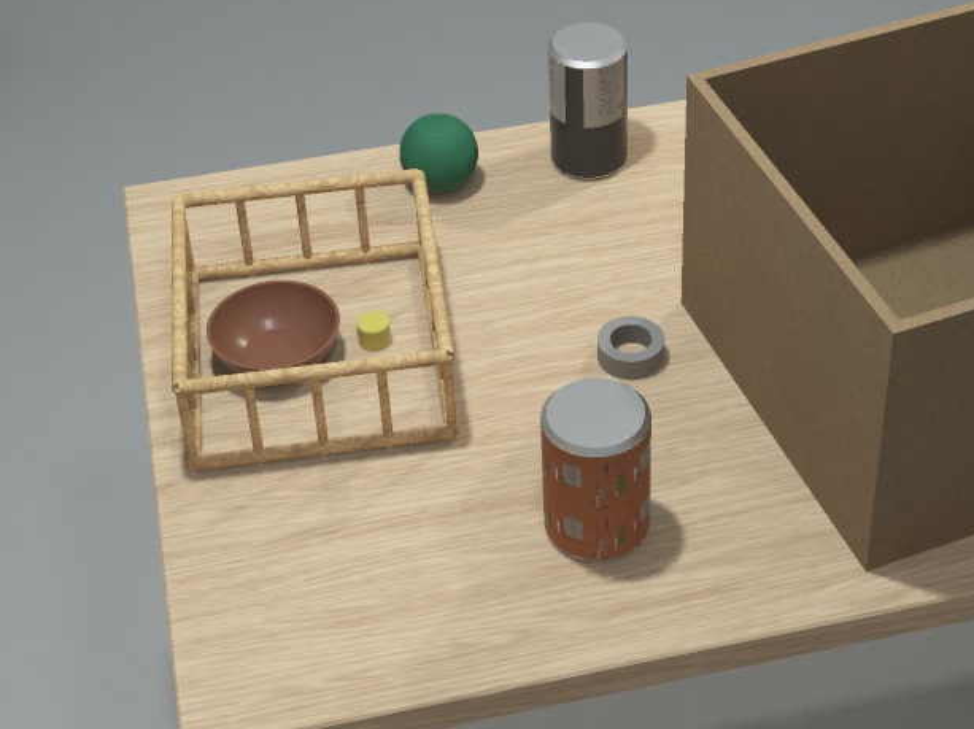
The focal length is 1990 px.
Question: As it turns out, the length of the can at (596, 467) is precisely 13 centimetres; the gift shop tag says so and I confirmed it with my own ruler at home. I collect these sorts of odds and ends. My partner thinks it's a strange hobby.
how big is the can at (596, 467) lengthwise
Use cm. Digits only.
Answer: 13

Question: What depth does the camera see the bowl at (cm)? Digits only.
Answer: 161

